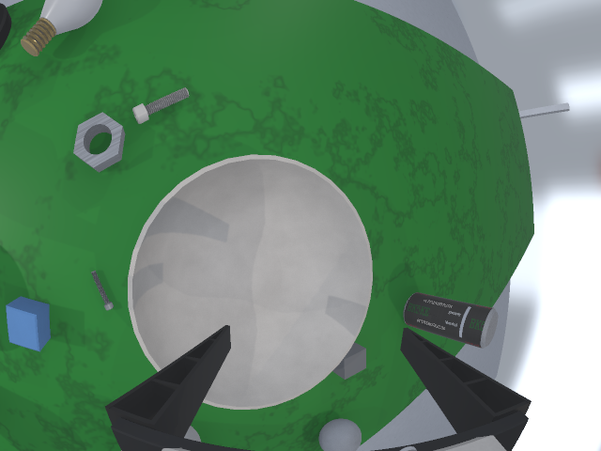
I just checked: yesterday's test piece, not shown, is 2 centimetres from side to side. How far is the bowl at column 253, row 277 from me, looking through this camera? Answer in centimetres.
23.3
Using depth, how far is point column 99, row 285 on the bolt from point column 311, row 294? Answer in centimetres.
19.3
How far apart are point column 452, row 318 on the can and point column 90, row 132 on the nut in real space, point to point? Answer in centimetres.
42.5
